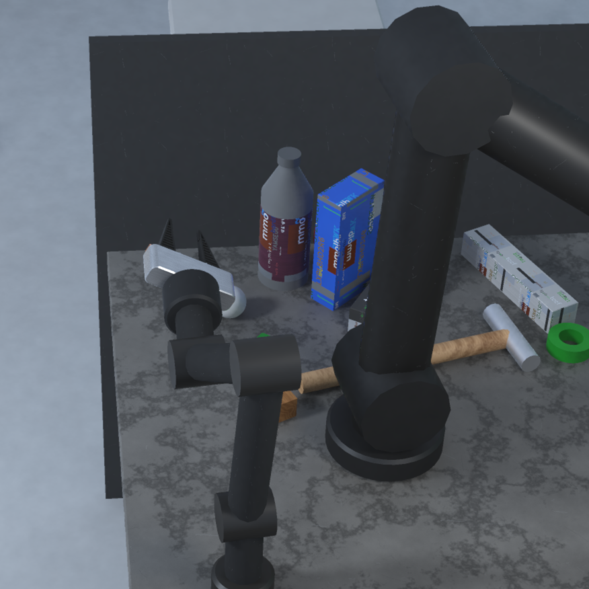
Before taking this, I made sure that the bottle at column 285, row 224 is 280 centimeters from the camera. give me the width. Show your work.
Depth = 280.0 cm (as stated)
Endpoints: (260, 217), (311, 220)
Apparent size = sqrt((311 - 260)^2 + (220 - 217)^2) = 51 px
Focal length: about 1660 px
Physical size = depth * apparent size / focal length = 280.0 * 51 / 1660 = 8.6 cm
